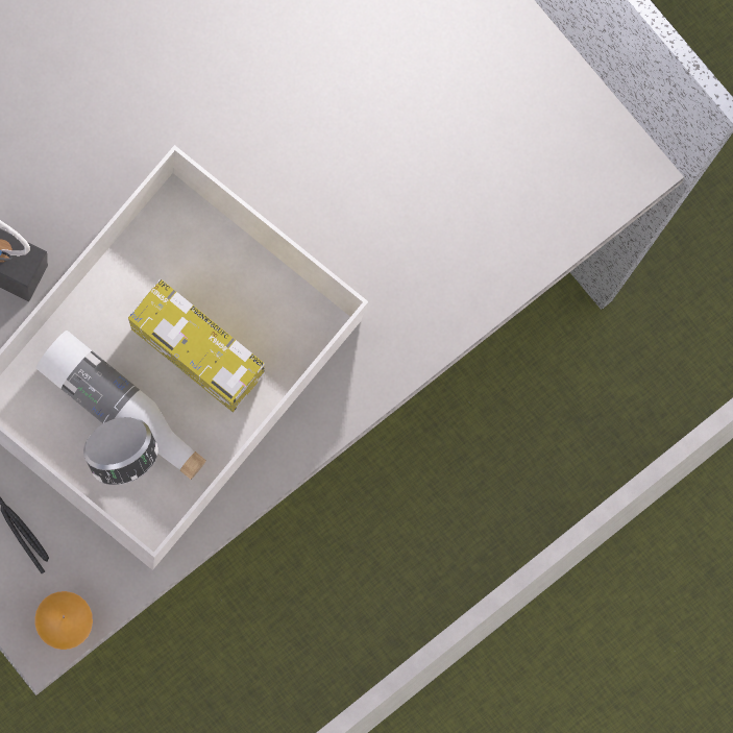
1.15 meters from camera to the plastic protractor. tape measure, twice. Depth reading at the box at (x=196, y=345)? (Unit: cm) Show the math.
True size ≈ 16.8 cm
Edge pixels: (141, 300), (250, 389)
Apparent size = √((250 − 141)² + (389 − 300)²) = 141 px
Focal length ≈ 3580 px
Depth = focal length × true size ÷ apparent size = 3580 × 16.8 ÷ 141 = 426.6 cm
